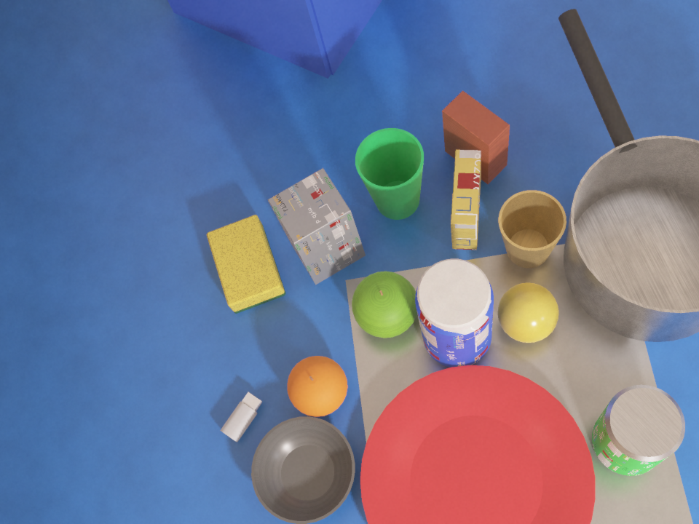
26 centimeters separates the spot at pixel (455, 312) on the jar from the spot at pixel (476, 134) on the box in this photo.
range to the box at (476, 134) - 104.1 centimeters
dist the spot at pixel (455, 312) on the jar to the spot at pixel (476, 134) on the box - 26 centimeters
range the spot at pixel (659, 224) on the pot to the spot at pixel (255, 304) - 53.2 centimeters
